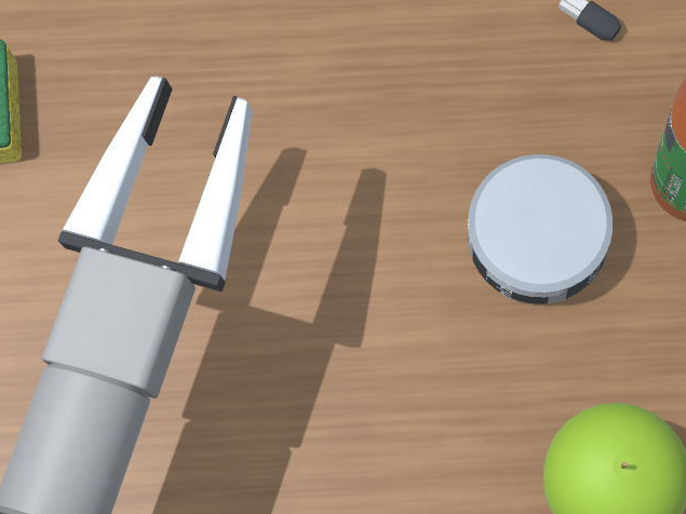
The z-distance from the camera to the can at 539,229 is 0.938 meters.
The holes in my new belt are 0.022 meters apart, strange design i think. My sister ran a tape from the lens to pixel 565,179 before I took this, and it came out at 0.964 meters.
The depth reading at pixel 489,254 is 0.954 meters.
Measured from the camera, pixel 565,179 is 0.964 meters away.
